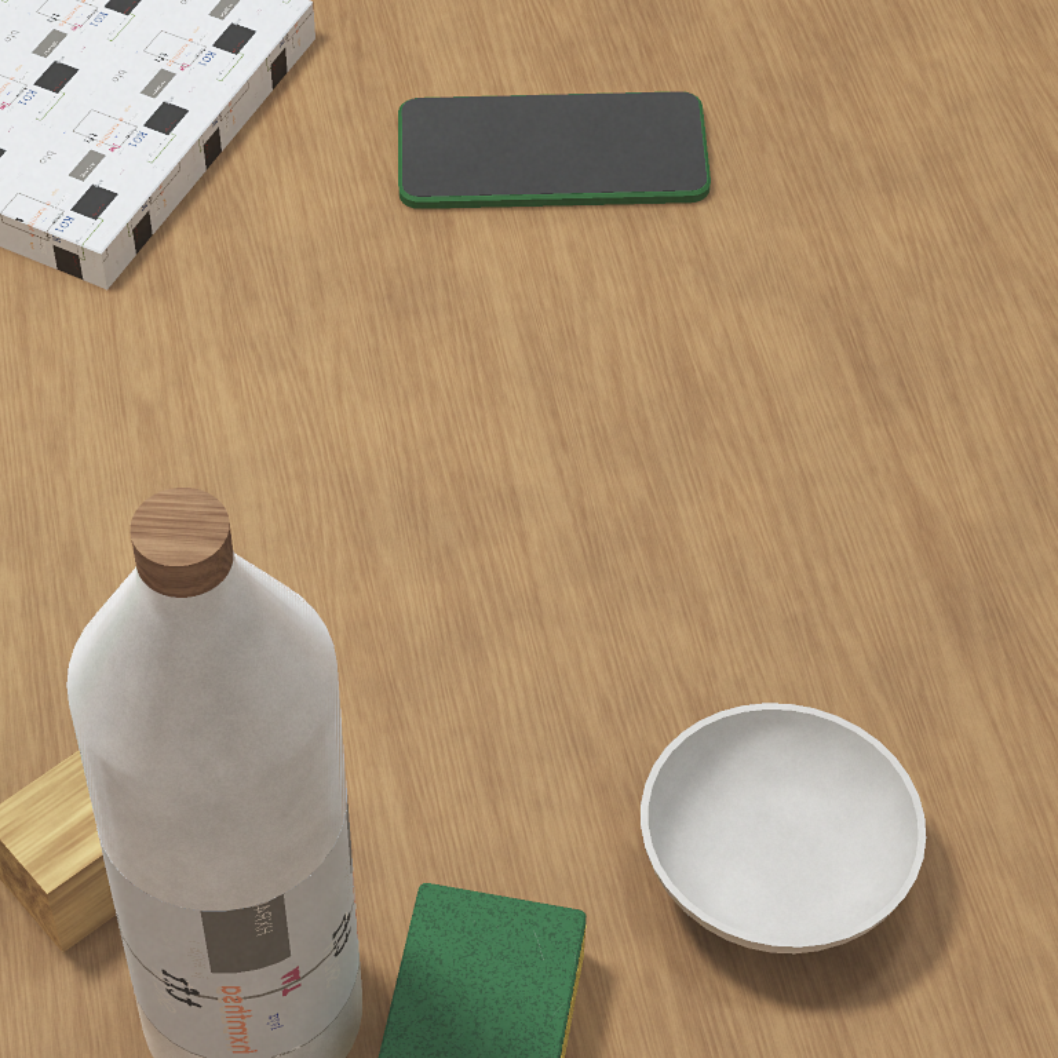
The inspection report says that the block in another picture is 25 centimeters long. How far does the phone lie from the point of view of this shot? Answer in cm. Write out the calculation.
Actual span ≈ 15.5 cm
Edges: (399, 153), (706, 146)
Span in pixels = √((706 − 399)² + (153 − 146)²) = 307 px
Focal length ≈ 2560 px
Distance = focal length × actual span / span in pixels = 2560 × 15.5 / 307 = 129.3 cm
